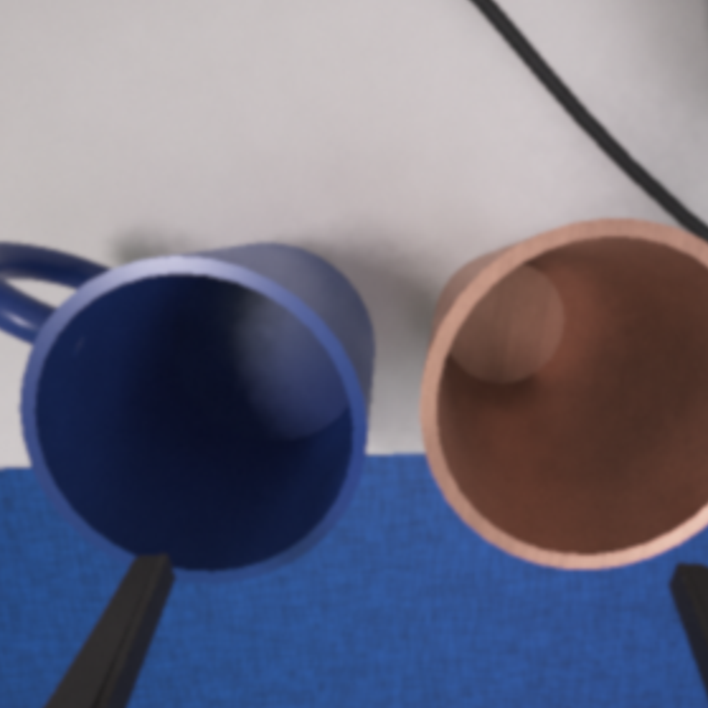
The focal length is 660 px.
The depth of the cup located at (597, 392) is 18.4 centimeters.
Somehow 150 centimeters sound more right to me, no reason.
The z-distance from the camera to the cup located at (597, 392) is 18.4 centimeters.
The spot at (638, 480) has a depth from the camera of 14.2 centimeters.
